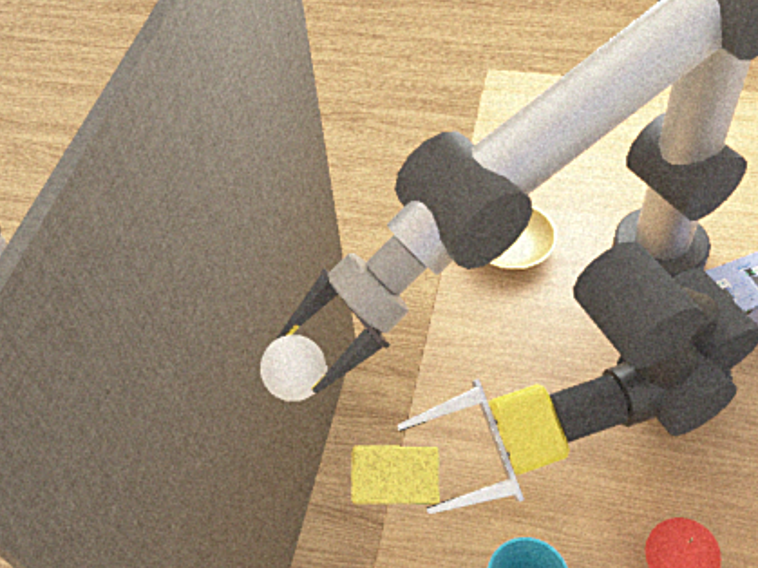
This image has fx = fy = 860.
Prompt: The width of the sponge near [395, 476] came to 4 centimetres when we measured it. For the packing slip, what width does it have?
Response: 4 centimetres

